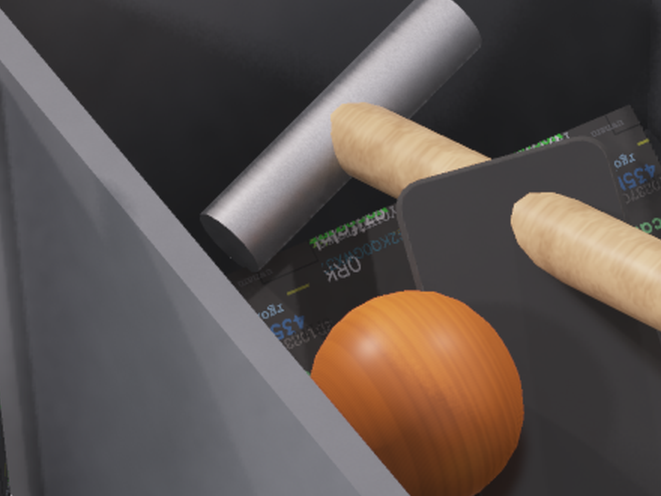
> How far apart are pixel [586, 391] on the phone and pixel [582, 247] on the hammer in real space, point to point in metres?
0.05
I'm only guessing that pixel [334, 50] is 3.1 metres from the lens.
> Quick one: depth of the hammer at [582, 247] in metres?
1.29
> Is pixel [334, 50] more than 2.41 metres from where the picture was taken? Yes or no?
No.
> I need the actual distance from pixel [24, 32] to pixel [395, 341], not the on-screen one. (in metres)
0.2
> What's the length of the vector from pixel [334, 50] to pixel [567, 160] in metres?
0.16
